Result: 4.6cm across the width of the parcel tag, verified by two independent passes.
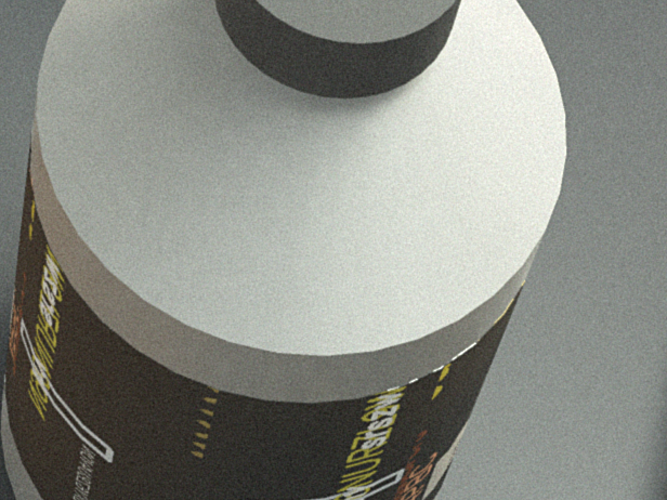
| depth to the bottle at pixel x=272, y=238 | 41.3cm |
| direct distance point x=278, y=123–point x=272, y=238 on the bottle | 1.5cm |
